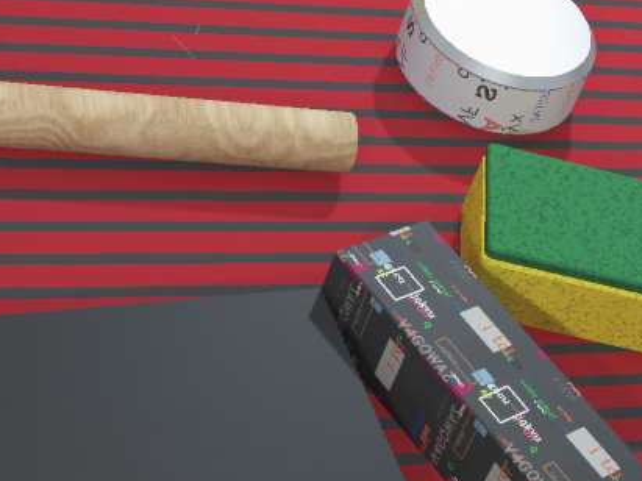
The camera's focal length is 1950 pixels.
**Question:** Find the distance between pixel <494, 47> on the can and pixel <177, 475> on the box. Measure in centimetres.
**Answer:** About 27.5 cm.

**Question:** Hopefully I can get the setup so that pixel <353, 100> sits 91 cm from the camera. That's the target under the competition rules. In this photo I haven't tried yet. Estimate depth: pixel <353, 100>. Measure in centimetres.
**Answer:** About 84.2 cm.

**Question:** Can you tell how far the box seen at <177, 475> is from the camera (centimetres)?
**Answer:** About 64.8 cm.

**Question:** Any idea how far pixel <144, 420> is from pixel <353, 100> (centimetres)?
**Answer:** About 23 cm.

